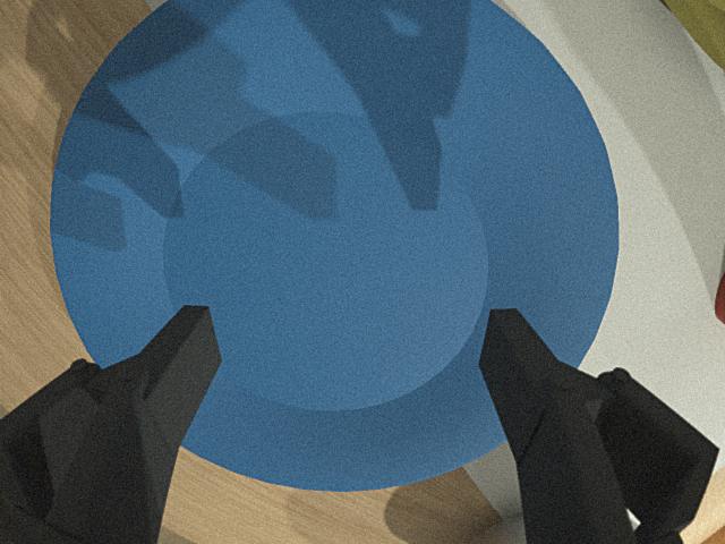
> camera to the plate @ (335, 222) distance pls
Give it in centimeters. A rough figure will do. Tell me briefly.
Roughly 12 cm.
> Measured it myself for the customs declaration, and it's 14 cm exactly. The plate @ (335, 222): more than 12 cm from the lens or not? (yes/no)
Yes.
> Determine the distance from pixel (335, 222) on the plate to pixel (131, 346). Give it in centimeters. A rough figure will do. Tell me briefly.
12 cm
